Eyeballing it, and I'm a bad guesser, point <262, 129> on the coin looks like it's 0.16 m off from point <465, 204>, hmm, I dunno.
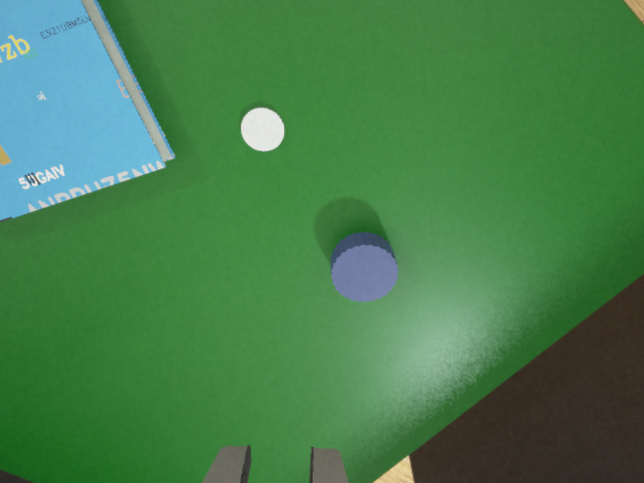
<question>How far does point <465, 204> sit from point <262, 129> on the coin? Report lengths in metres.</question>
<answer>about 0.121 m</answer>
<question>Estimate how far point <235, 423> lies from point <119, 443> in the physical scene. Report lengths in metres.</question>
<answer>about 0.094 m</answer>
